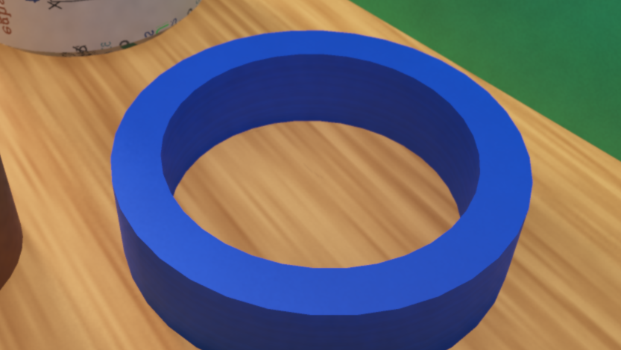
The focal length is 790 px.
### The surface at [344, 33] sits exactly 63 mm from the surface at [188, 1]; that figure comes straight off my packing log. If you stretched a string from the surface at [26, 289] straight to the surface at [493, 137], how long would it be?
118 mm

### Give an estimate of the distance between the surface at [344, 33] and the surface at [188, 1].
63 mm

